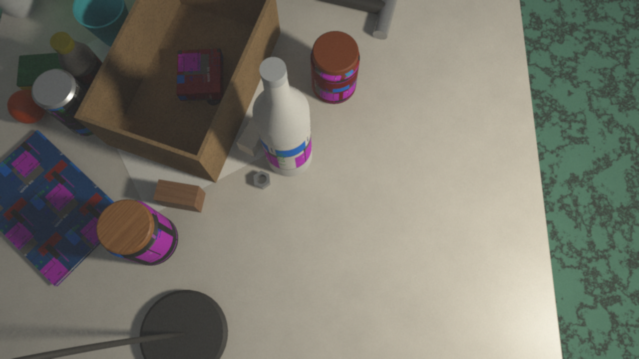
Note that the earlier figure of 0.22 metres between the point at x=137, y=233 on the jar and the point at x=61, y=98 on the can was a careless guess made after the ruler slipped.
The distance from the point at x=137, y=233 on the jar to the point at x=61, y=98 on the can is 0.243 metres.
